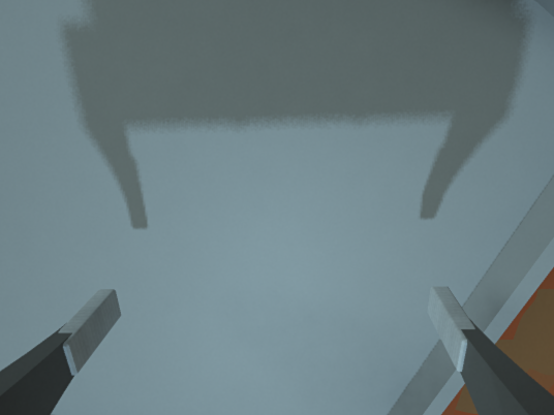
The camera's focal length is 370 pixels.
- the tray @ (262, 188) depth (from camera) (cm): 13.6
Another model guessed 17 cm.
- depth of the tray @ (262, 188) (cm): 13.6
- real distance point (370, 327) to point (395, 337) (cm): 1.2
